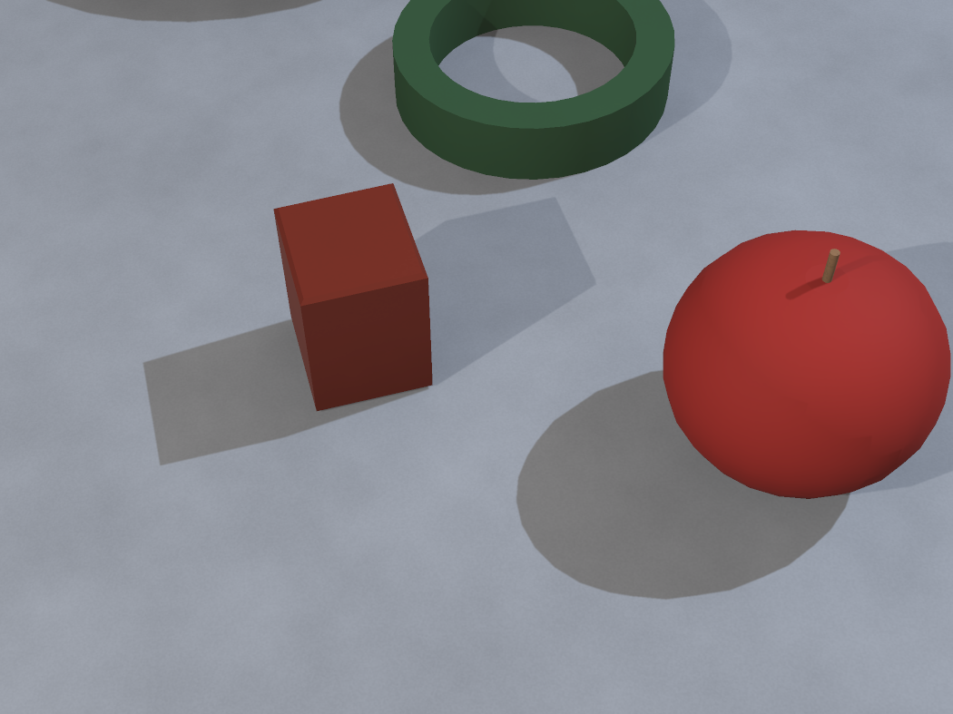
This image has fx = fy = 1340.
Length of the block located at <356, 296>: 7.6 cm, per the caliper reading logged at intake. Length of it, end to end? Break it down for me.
True size ≈ 7.6 cm (given)
So the length is 7.6 cm.
